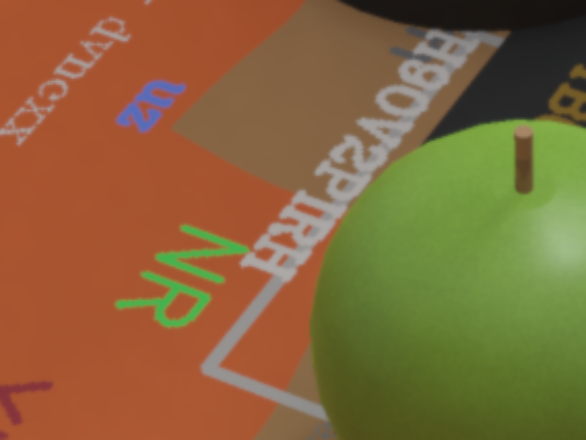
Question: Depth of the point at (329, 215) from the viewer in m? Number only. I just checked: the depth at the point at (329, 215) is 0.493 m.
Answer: 0.493

